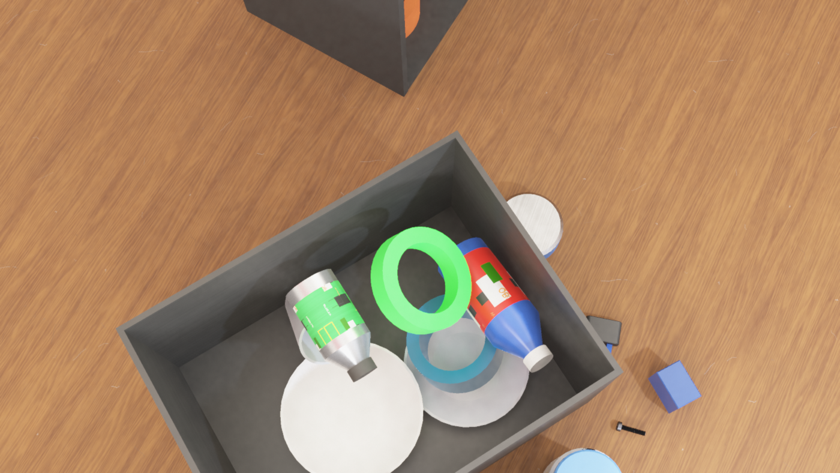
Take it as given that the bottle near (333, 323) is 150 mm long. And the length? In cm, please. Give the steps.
Actual size ≈ 15.0 cm (given)
No estimate is needed, so the answer is 15.0 cm.
